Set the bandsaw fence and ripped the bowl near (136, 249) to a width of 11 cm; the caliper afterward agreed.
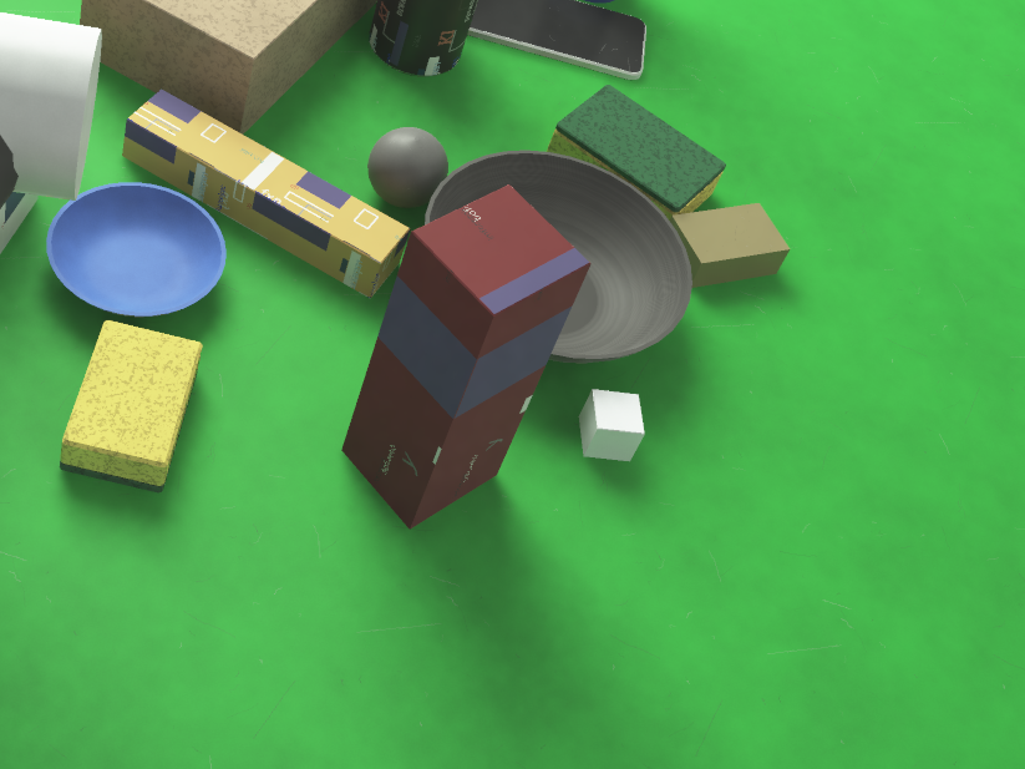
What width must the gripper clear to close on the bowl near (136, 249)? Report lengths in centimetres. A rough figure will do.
Edge to edge, the bowl near (136, 249) spans 11 cm.
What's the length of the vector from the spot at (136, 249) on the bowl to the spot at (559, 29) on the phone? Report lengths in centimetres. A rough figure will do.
Straight-line distance, the spot at (136, 249) on the bowl to the spot at (559, 29) on the phone: 42 cm.
